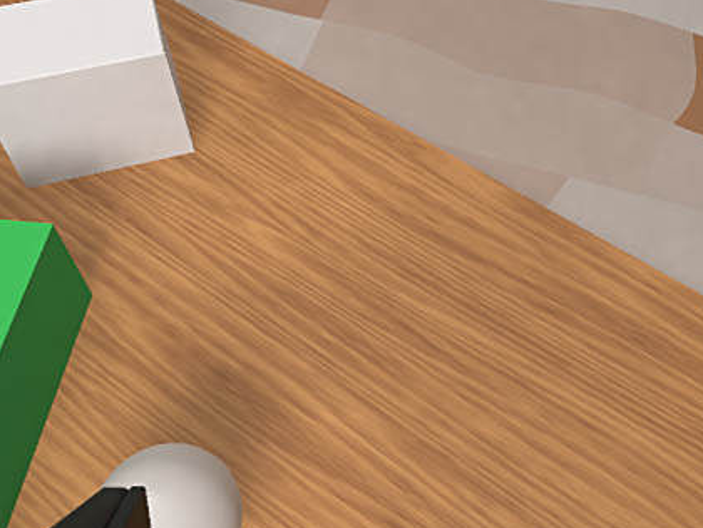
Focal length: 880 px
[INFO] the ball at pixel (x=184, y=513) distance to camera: 8.3 inches.
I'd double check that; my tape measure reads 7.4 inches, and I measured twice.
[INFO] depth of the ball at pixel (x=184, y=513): 7.4 inches.
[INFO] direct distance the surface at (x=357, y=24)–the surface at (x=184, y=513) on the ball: 7.4 inches.
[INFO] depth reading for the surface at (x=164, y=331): 9.7 inches.
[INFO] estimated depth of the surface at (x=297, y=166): 10.8 inches.
